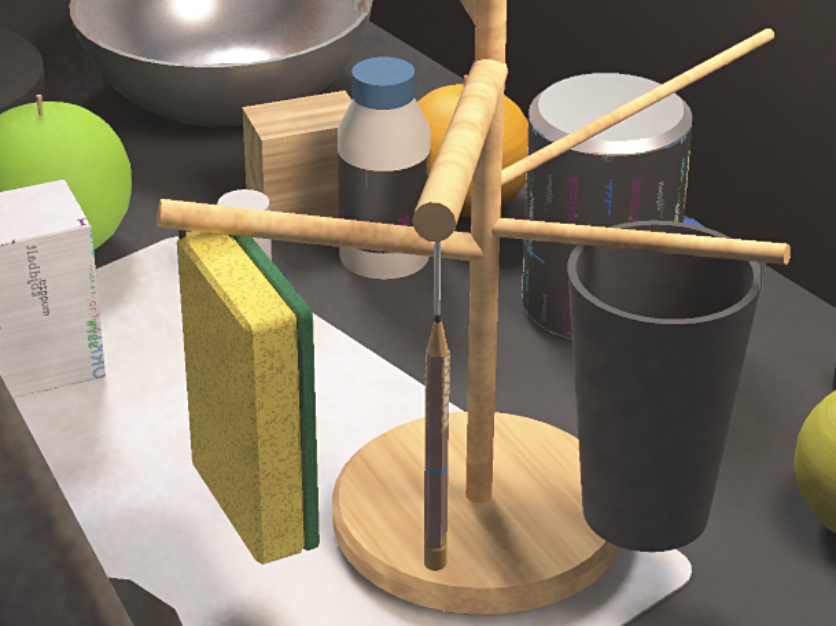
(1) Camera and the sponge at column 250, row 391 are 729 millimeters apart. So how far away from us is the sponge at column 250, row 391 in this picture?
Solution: From what you told me, 729 millimeters.
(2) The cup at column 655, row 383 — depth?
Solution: It's 733 millimeters away.
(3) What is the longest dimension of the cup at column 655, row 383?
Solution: It's 114 millimeters long.
